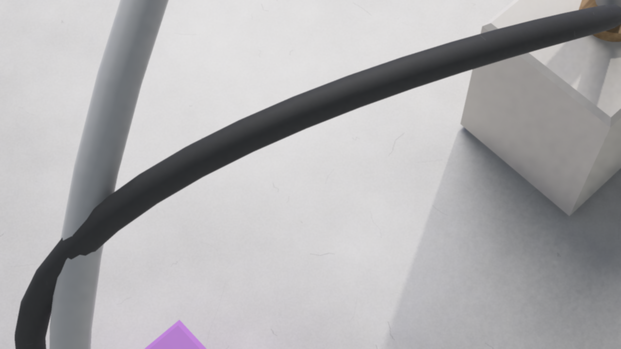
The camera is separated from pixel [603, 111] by 0.358m.
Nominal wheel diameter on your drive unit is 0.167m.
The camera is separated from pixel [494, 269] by 0.407m.
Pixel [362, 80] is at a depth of 0.242m.
